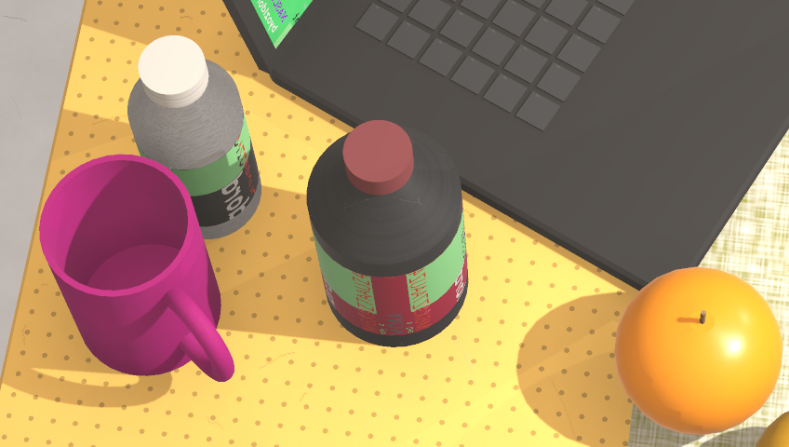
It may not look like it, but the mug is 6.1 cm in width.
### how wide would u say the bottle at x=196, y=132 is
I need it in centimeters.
Approx. 4.6 cm

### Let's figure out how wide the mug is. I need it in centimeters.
6.1 cm

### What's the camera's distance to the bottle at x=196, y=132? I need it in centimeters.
Approx. 100.6 cm

